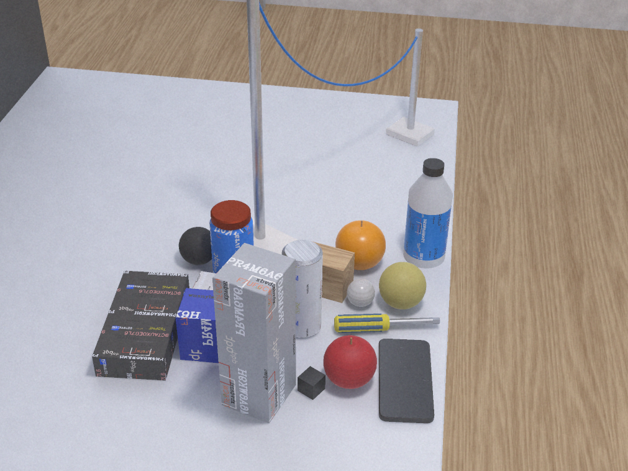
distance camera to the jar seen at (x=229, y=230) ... 49.8 inches
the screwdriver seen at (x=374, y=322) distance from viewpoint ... 48.5 inches
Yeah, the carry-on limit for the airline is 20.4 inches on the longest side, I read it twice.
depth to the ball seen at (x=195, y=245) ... 52 inches
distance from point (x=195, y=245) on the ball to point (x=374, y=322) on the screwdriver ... 11.3 inches
